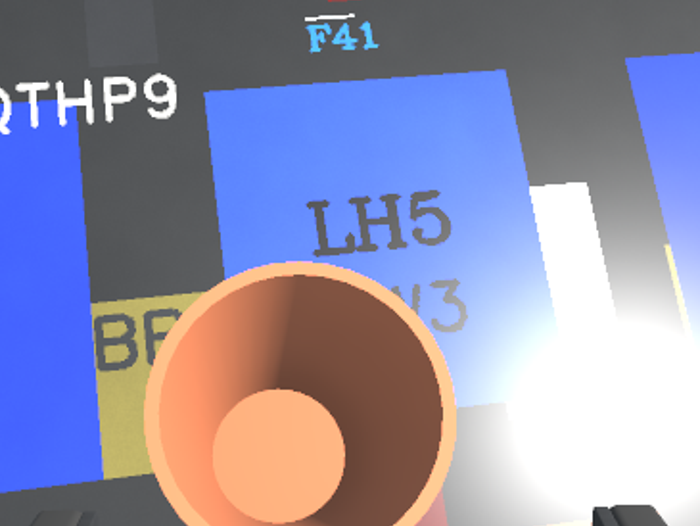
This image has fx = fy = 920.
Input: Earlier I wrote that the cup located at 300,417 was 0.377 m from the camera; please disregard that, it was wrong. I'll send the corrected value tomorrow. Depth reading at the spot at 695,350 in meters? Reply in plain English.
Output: The distance from the camera to the spot at 695,350 is 0.31 m.
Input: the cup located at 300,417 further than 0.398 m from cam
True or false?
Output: false
